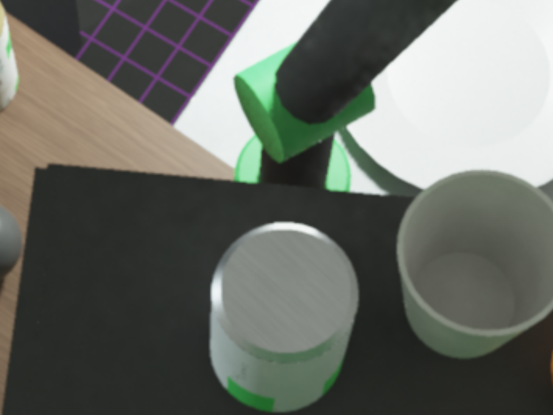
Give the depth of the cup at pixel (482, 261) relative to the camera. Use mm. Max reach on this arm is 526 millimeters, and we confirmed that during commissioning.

1078 millimeters

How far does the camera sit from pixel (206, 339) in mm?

1059 millimeters

